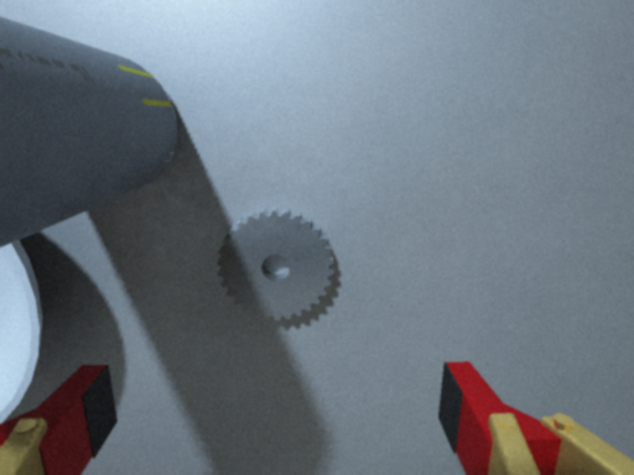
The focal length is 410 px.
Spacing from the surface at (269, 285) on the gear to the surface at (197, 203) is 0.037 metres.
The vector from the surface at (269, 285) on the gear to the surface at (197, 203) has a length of 0.037 metres.
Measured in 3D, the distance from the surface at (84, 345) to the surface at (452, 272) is 0.139 metres.
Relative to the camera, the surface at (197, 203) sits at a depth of 0.14 metres.
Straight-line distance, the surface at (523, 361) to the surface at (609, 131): 0.089 metres.
